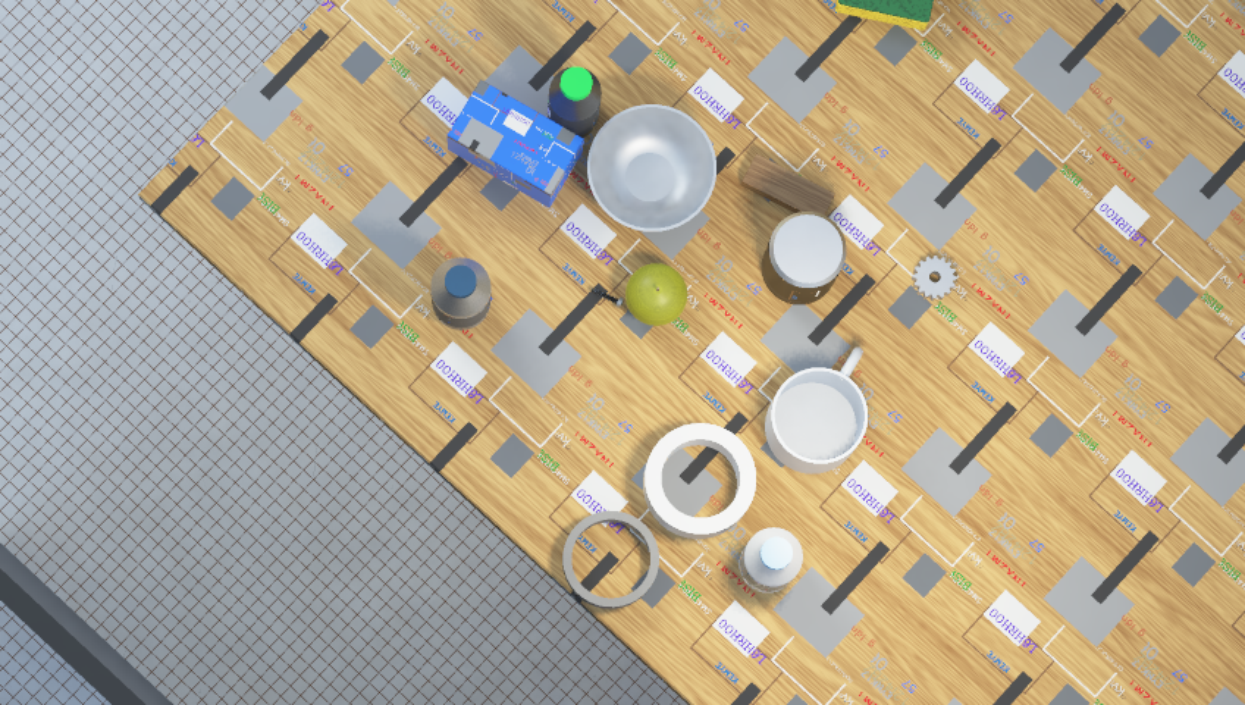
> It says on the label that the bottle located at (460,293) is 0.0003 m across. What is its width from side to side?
About 0.05 m, going by the photo. Is 0.0003 m a typo?
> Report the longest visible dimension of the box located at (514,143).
0.12 m
